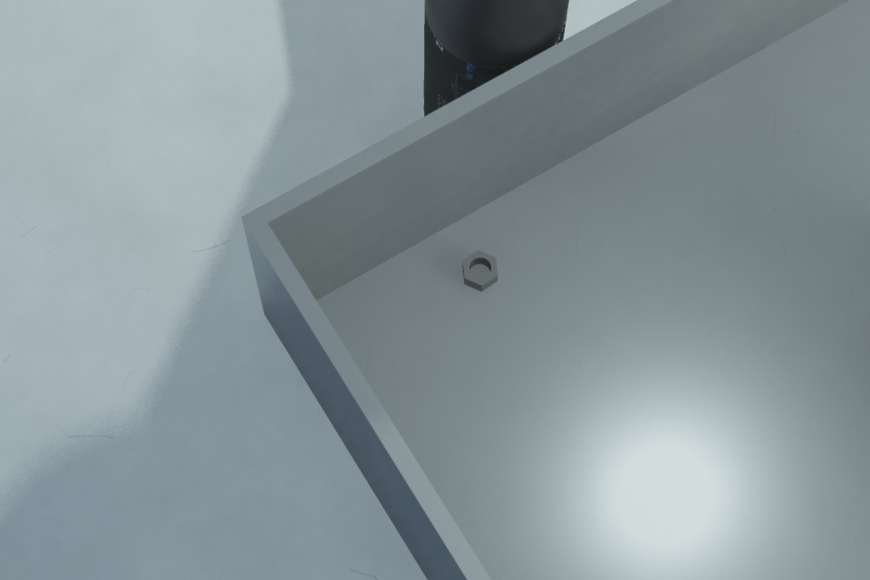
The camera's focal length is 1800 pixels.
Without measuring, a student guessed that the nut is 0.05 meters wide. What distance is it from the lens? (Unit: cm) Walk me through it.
Physical size: about 1.6 cm
Endpoints: (463, 270), (497, 270)
Apparent size = 497 - 463 = 34 px
Distance = focal length * physical size / apparent size = 1800 * 1.6 / 34 = 84.7 cm
